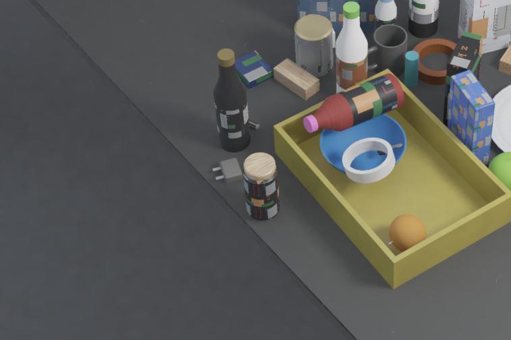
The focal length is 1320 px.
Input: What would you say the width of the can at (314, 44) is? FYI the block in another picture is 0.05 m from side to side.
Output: 0.07 m
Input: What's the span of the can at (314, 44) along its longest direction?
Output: 0.12 m
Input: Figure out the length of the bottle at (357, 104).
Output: 0.2 m
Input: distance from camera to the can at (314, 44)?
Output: 2.56 m
